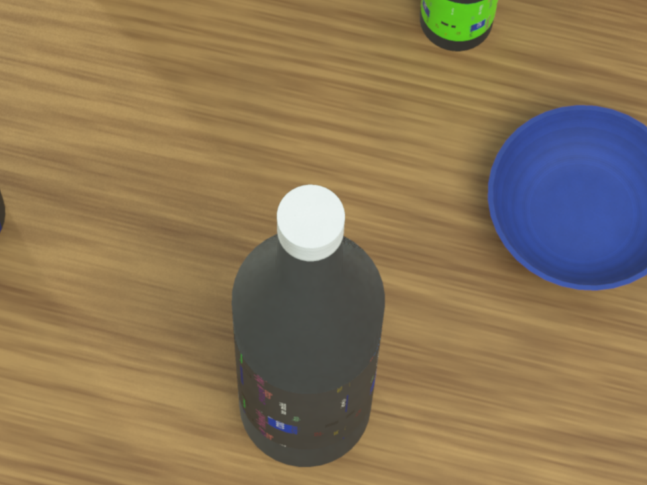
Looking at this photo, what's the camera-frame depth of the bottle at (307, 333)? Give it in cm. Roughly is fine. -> Roughly 103 cm.
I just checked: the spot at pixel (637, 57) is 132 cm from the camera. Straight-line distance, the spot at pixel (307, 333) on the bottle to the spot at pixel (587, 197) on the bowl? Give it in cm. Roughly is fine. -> 31 cm
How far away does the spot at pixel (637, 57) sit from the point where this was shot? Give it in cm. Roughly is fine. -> 132 cm from the camera.
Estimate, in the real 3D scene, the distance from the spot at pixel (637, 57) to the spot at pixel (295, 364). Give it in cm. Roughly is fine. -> Straight line: 38 cm.
